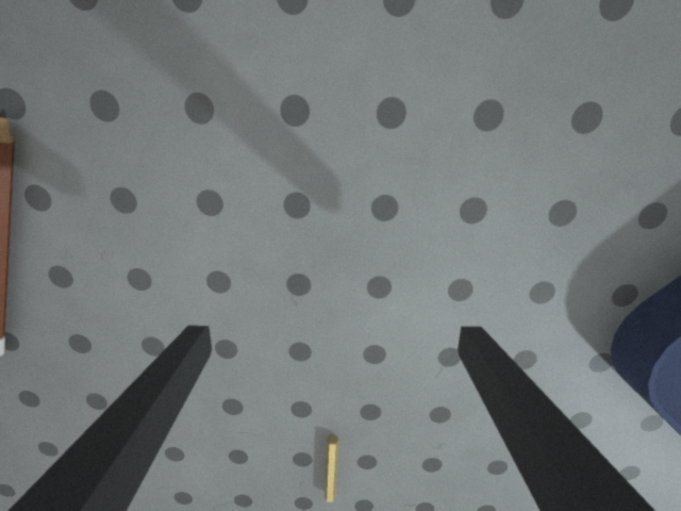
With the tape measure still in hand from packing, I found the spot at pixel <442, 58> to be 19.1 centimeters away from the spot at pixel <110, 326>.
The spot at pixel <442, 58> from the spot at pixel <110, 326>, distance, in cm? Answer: 19.1 centimeters.
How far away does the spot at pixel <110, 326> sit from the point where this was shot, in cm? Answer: About 17.5 centimeters.
